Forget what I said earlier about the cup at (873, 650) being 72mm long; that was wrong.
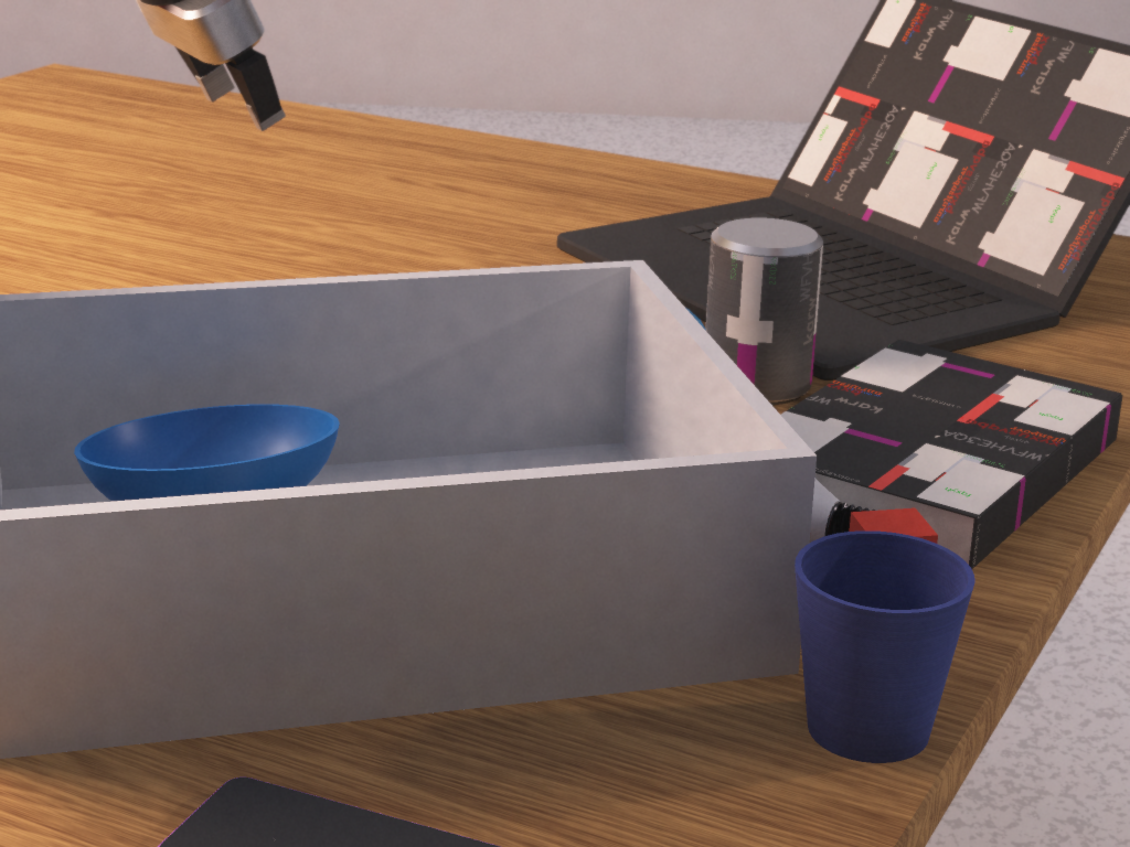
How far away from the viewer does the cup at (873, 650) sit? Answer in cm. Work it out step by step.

Physical size ≈ 11.0 cm
Edge pixels: (884, 532), (884, 762)
Apparent size = 762 − 532 = 230 px
Focal length ≈ 1970 px
Depth = focal length × physical size / apparent size = 1970 × 11.0 / 230 = 94.2 cm
